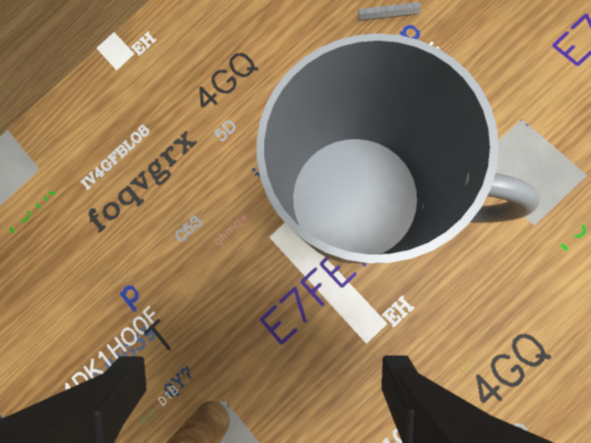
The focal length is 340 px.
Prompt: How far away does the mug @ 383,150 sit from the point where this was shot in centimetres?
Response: 24.2

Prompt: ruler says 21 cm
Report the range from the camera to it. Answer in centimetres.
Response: 21

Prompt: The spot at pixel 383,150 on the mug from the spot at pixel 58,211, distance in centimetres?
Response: 21.6

